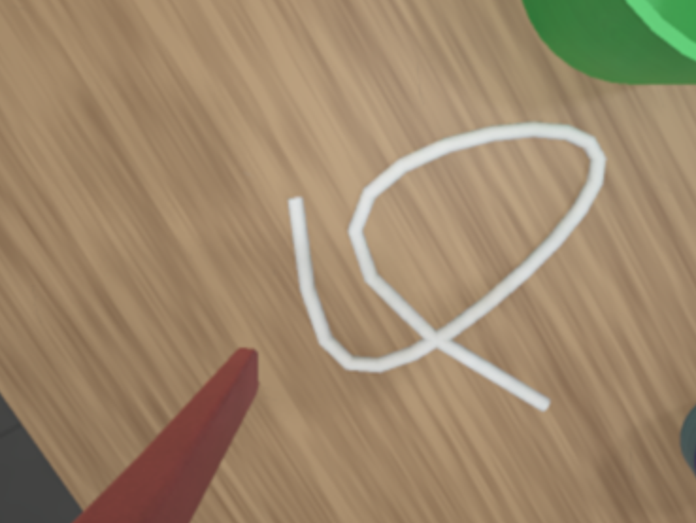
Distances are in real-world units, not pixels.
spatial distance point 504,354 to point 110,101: 7.3 inches
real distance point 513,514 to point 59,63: 10.2 inches
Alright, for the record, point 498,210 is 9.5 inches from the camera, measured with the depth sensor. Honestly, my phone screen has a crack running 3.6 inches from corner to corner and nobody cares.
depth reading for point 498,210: 9.5 inches
